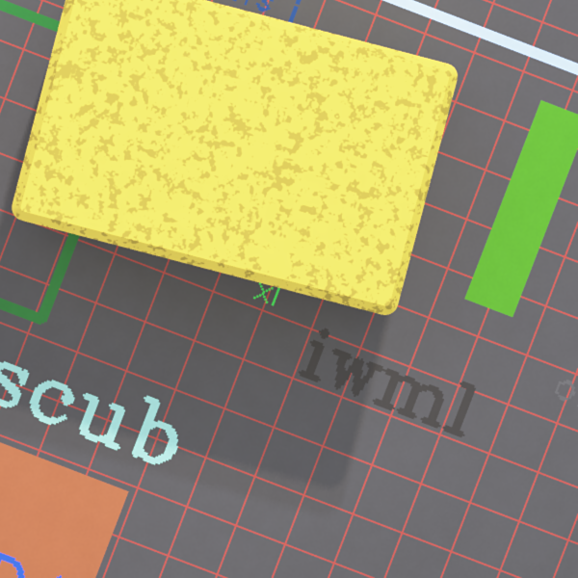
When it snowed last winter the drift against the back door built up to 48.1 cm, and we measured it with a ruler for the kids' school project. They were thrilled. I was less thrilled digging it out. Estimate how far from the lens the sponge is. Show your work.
Real size ≈ 5.6 cm
Edge pixels: (201, 267), (267, 16)
Size in pixels = √((267 − 201)² + (267 − 16)²) = 260 px
Focal length ≈ 2390 px
Distance from the camera = focal length × real size ÷ size in pixels = 2390 × 5.6 ÷ 260 = 51.5 cm
